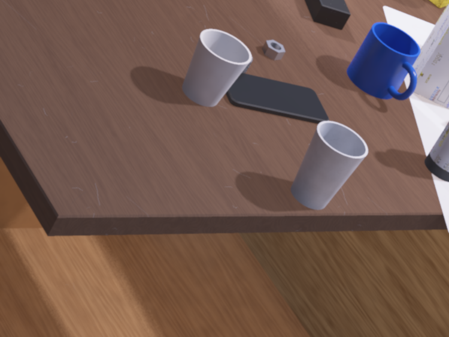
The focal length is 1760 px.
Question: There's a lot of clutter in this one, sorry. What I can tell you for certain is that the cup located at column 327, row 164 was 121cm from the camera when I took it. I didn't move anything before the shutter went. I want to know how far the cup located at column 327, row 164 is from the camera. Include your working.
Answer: Distance ≈ 121.0 cm (given)
No estimate is needed, so the answer is 121.0 cm.
